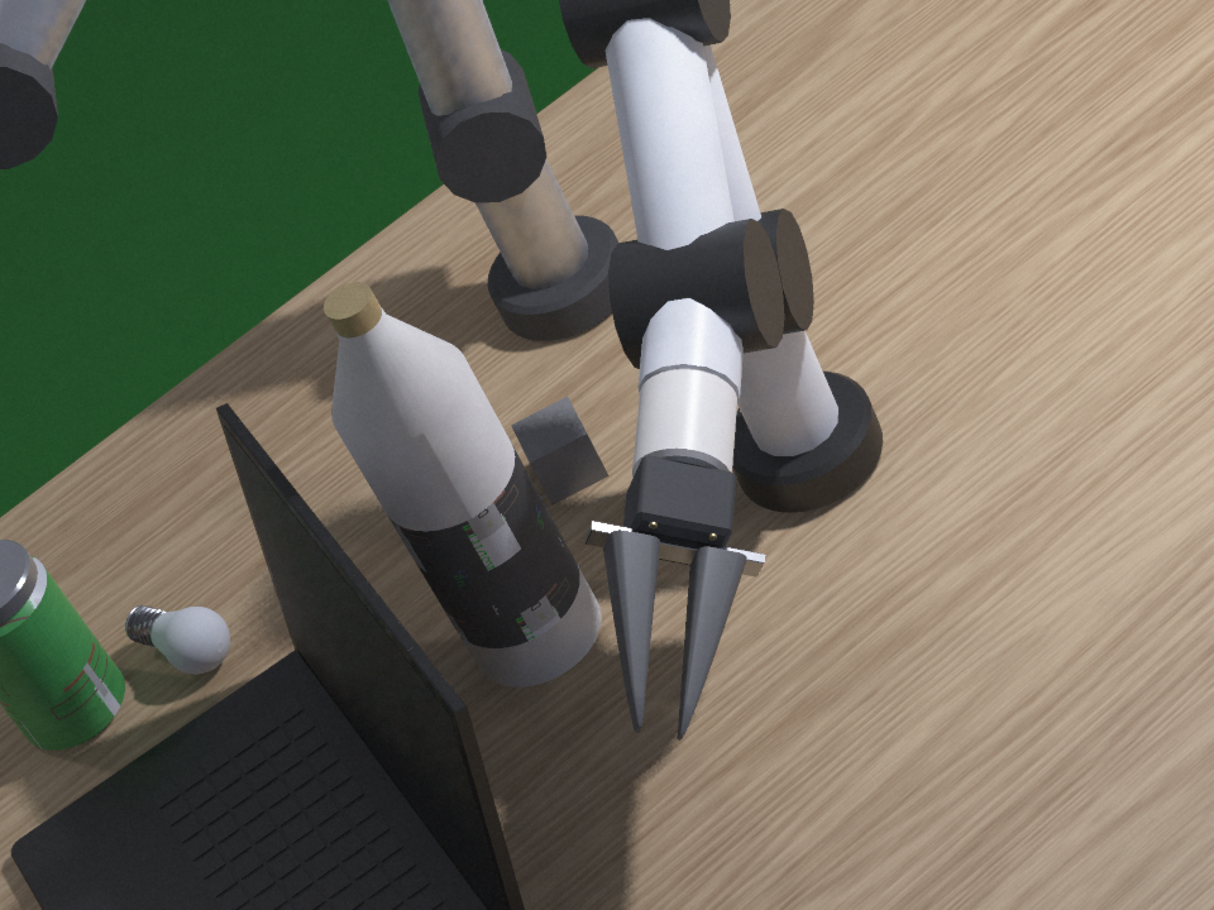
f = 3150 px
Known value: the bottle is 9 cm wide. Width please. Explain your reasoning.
Actual size ≈ 9.0 cm (given)
No estimate is needed, so the answer is 9.0 cm.
